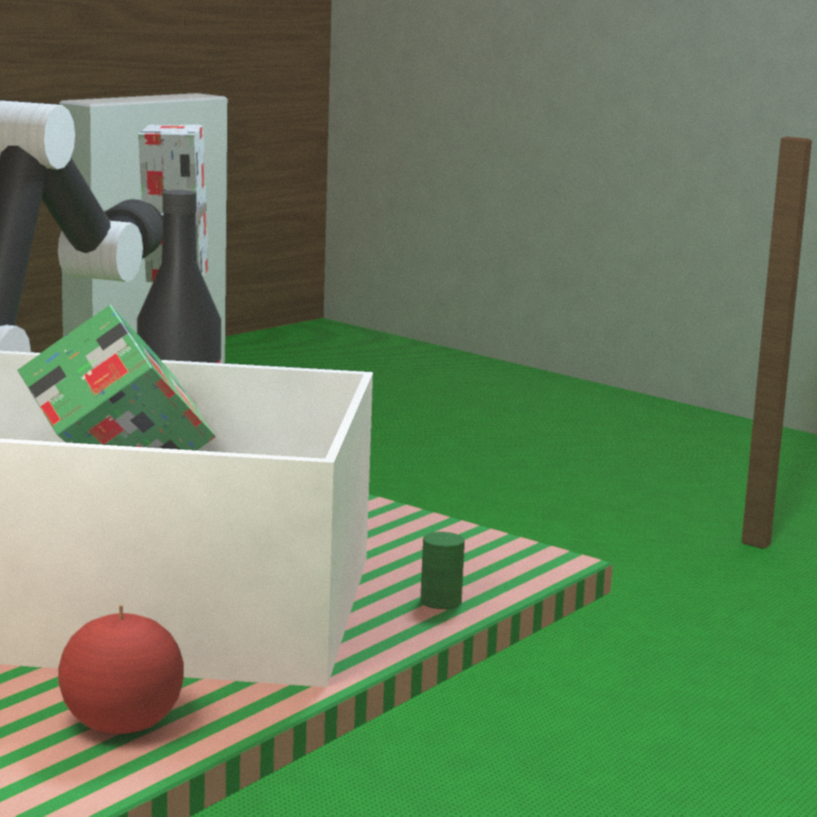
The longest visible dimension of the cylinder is 6 cm.
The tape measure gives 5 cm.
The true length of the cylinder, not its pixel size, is 5 cm.
